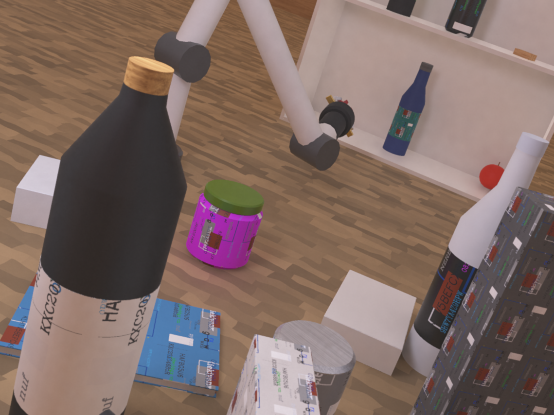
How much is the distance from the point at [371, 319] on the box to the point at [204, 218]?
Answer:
The distance is about 9.6 inches.
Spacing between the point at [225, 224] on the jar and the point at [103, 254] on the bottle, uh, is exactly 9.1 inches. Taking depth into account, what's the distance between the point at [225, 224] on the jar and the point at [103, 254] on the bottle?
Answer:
You said it's 9.1 inches.
